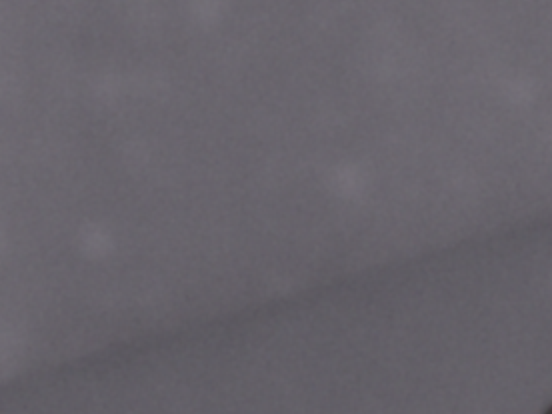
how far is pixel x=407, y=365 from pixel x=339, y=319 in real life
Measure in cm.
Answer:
About 21 cm
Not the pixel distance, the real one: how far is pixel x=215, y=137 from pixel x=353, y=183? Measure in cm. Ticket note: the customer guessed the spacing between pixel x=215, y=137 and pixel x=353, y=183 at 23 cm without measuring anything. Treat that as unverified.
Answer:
About 21 cm
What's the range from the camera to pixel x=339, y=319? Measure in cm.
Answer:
About 480 cm
